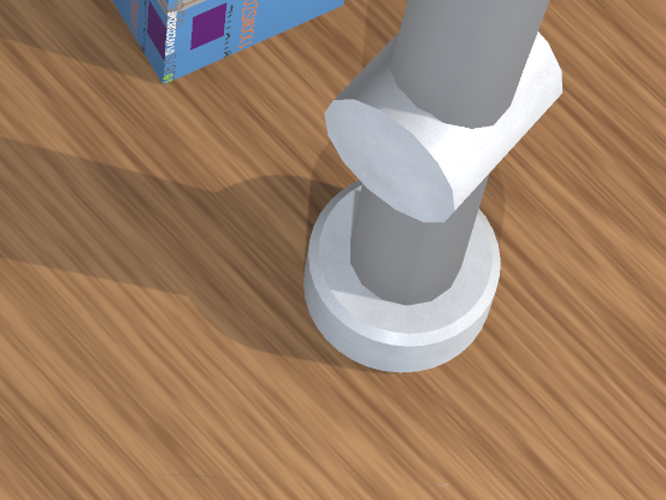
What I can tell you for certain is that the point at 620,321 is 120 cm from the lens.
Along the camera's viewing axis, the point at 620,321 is 120 cm out.
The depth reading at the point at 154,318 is 118.1 cm.
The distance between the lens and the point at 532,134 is 123.7 cm.
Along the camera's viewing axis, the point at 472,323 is 115.8 cm out.
